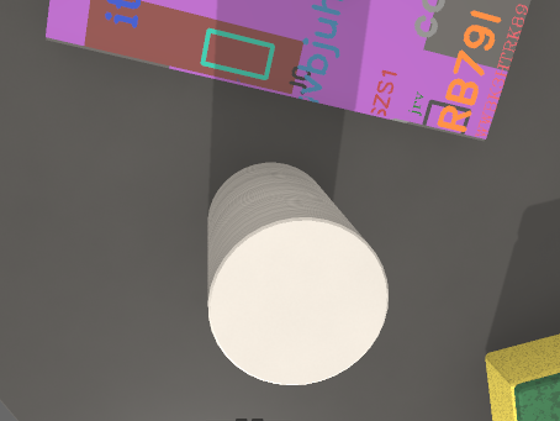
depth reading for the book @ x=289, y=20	220 mm
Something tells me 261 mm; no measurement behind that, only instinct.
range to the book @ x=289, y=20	220 mm
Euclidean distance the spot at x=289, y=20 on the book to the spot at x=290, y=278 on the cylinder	107 mm
